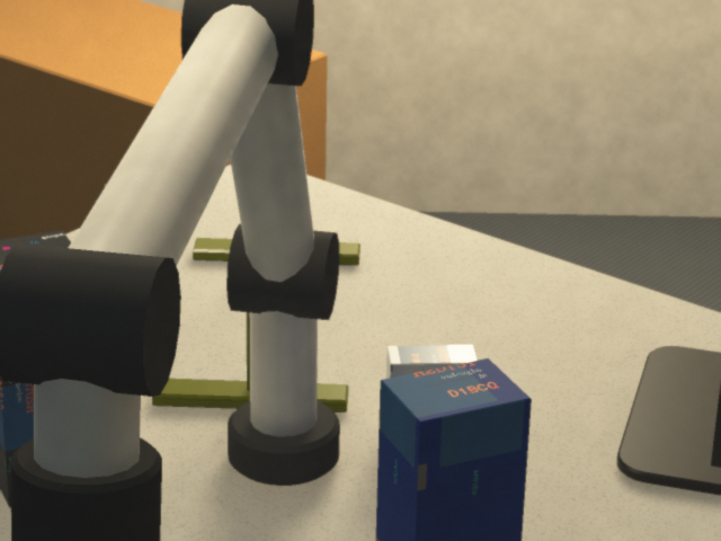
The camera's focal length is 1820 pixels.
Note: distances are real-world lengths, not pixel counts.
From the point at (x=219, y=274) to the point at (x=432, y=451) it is 57.1 centimeters.
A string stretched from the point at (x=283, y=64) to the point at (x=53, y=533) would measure 38.7 centimeters.
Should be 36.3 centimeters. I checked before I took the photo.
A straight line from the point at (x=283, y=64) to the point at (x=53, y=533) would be 36.3 centimeters long.
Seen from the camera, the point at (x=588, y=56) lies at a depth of 378.2 centimeters.
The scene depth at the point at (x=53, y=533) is 80.3 centimeters.
